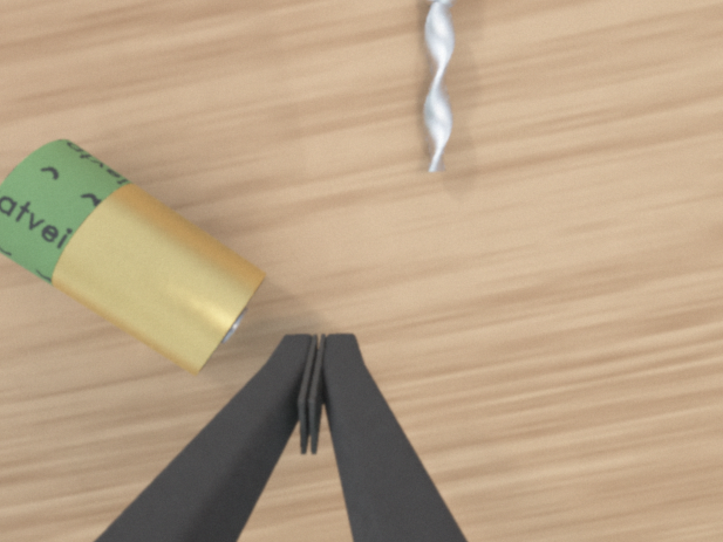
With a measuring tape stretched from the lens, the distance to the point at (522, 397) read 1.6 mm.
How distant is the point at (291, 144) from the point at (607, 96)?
roughly 89 mm
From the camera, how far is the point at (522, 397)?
That 1.6 mm doesn't fit this picture. I'd estimate 174 mm.
